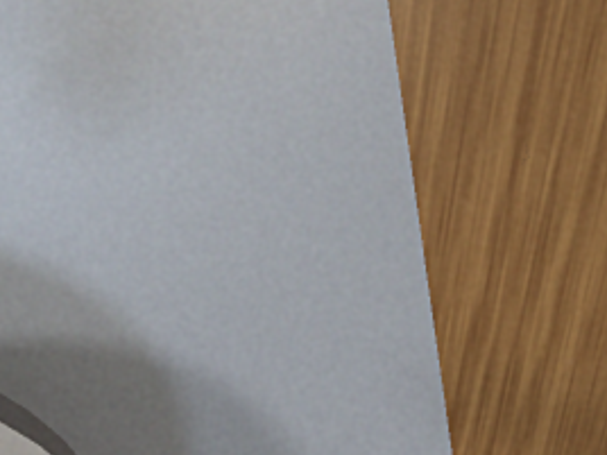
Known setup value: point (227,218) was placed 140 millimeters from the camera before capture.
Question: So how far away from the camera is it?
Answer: 140 millimeters

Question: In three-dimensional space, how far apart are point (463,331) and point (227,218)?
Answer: approximately 35 millimeters

